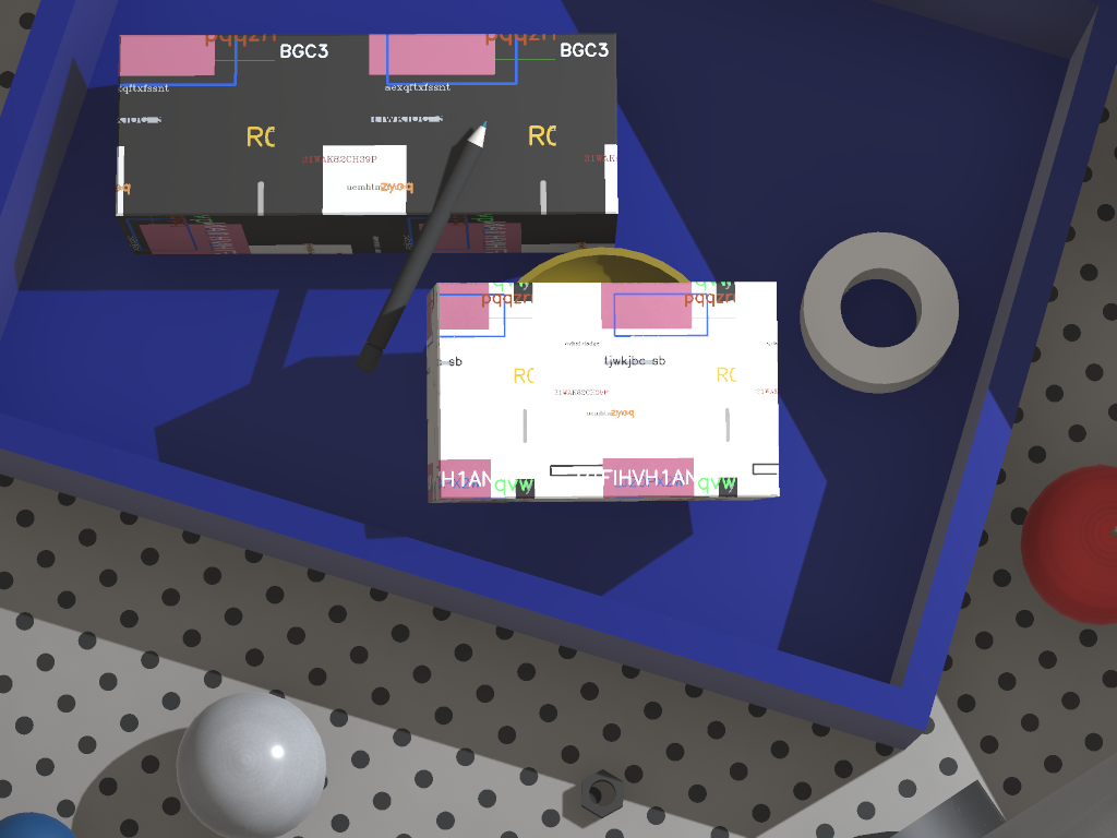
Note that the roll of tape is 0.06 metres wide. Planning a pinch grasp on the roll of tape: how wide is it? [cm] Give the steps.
Real size = 6.0 cm (given)
No estimate is needed, so the answer is 6.0 cm.
